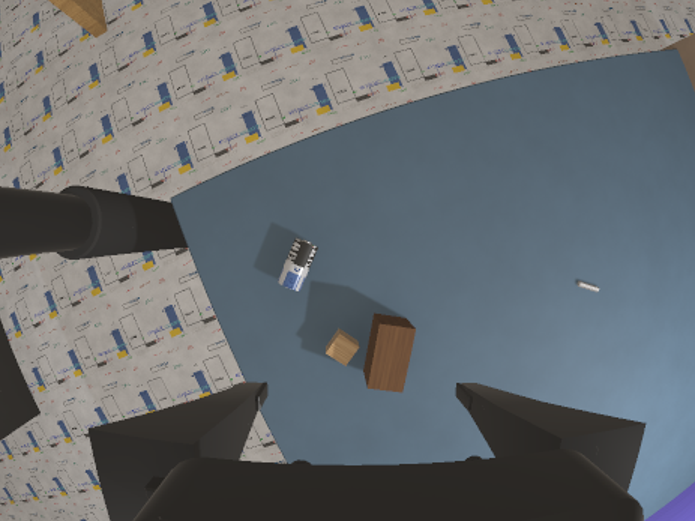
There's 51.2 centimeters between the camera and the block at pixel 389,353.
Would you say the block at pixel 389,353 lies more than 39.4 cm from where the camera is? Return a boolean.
true
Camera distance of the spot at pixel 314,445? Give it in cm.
59.1 cm
